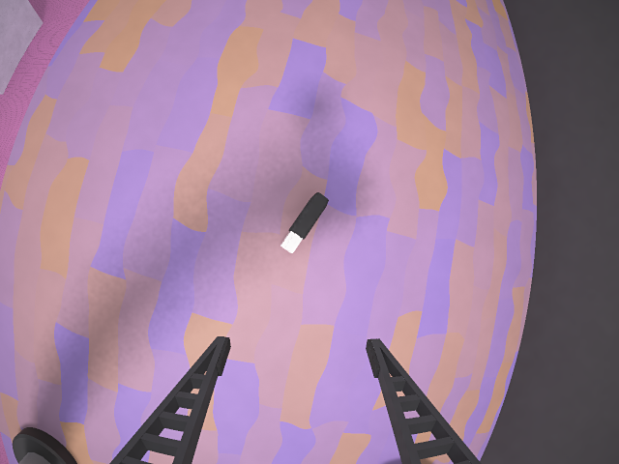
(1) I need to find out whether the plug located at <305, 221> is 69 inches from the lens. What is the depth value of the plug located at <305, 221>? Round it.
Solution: 10 inches
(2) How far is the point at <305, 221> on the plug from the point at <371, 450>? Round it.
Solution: 11 inches
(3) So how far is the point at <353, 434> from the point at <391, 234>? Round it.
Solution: 9 inches
